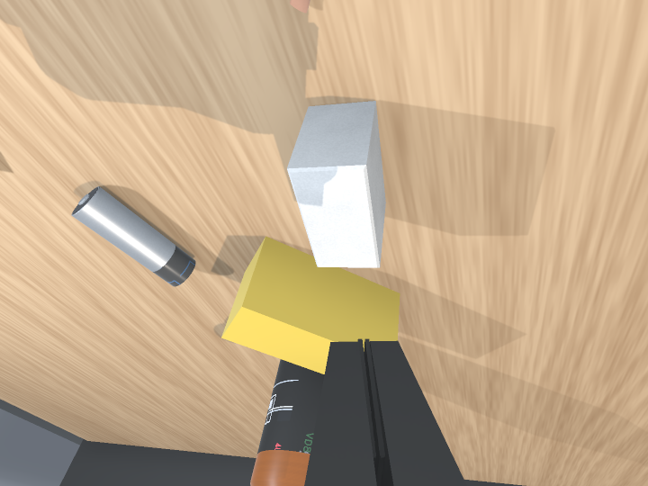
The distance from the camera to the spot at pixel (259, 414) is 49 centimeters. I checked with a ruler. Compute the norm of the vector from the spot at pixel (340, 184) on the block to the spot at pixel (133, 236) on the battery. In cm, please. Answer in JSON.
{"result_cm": 14.4}
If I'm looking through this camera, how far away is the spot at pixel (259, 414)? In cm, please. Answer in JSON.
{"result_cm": 49}
